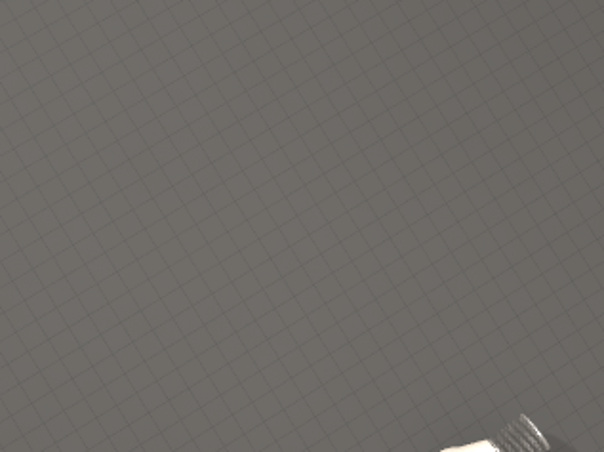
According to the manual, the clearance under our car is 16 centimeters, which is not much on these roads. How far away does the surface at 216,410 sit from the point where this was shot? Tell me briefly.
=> The camera sees the surface at 216,410 at a depth of 23.5 centimeters.
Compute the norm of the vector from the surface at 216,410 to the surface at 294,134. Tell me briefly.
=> The straight-line distance between the surface at 216,410 and the surface at 294,134 is 11.5 centimeters.
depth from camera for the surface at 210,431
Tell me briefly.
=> In camera coordinates, the surface at 210,431 has a depth of 23.4 centimeters.
